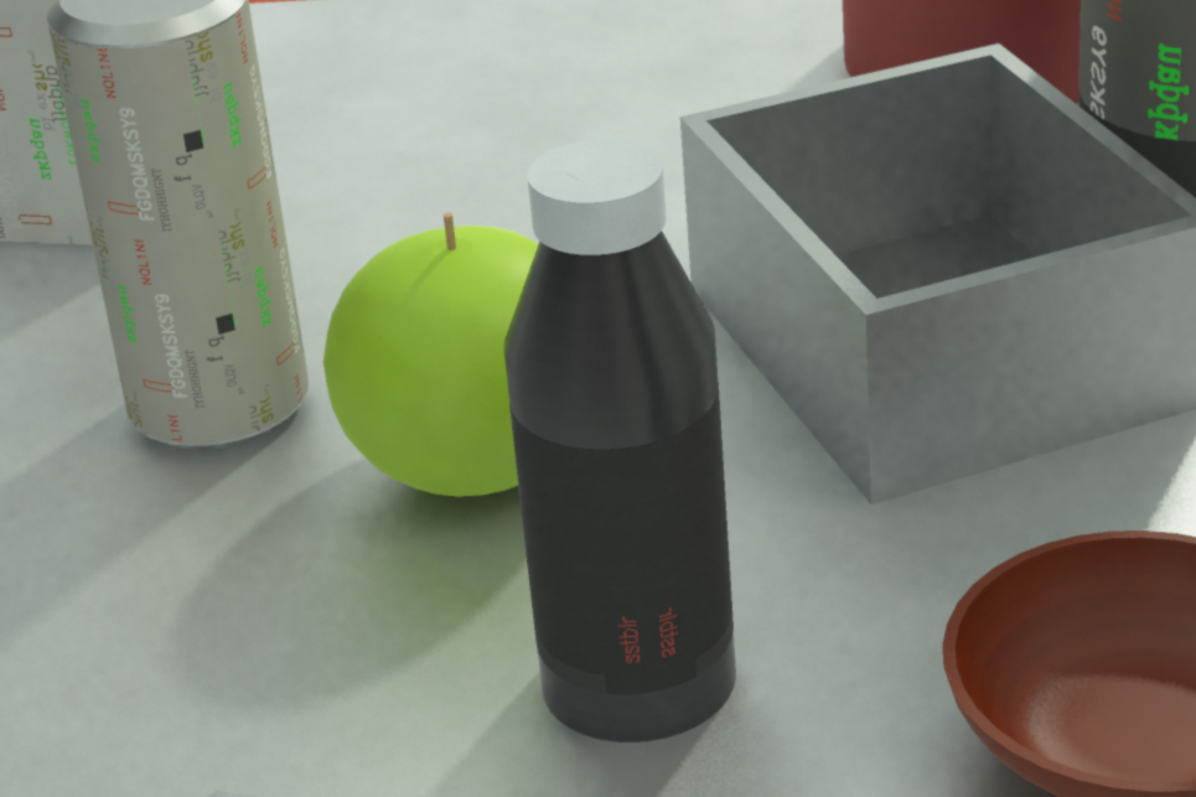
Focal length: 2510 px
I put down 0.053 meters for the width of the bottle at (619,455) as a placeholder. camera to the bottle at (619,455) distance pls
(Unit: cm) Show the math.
True span ≈ 4.7 cm
Edges: (515, 448), (720, 433)
Span in pixels = √((720 - 515)² + (448 - 433)²) = 206 px
Distance from the camera = focal length · true span / span in pixels = 2510 · 4.7 / 206 = 57.3 cm
